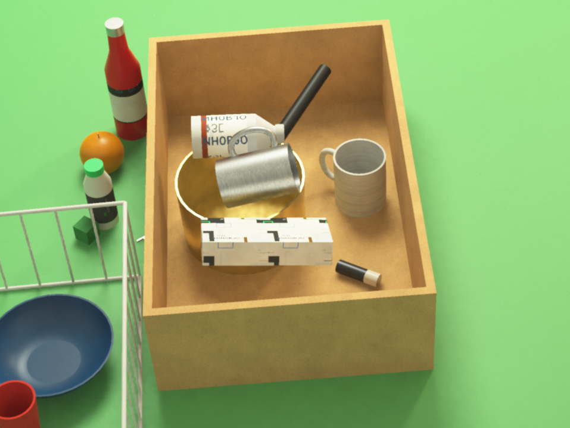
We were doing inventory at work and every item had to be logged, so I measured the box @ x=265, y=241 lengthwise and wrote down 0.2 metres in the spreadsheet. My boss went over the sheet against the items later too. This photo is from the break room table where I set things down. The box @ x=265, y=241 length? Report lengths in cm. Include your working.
Real size ≈ 20.0 cm (from the question)
So the length is 20.0 cm.
